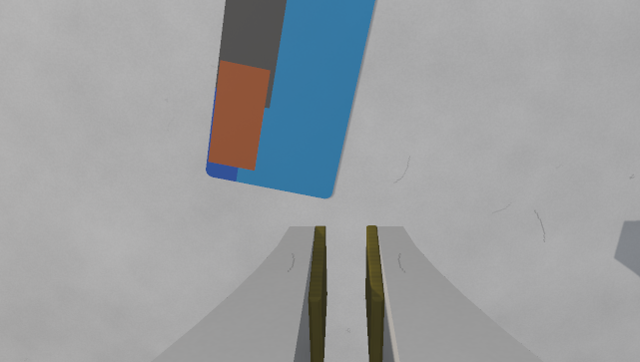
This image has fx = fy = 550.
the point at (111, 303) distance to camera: 0.26 metres
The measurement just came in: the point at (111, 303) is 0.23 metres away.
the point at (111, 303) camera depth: 0.23 metres
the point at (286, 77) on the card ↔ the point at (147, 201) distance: 0.073 metres
